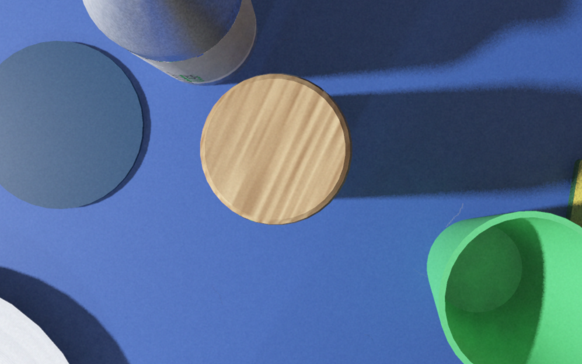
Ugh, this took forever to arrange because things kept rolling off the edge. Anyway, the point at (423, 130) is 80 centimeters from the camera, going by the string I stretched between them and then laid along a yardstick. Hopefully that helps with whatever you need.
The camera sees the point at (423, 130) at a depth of 80 centimeters.
